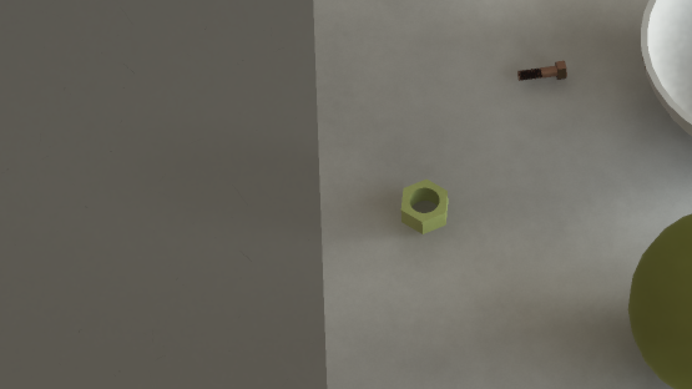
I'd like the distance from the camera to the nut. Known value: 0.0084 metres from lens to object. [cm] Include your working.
0.0084 metres can't be right, so I'll go by the picture.
Physical span ≈ 1.9 cm
Endpoints: (402, 206), (446, 206)
Span in the image = 446 − 402 = 44 px
Focal length ≈ 1570 px
Depth = focal length × physical span ÷ span in the image = 1570 × 1.9 ÷ 44 = 67.8 cm
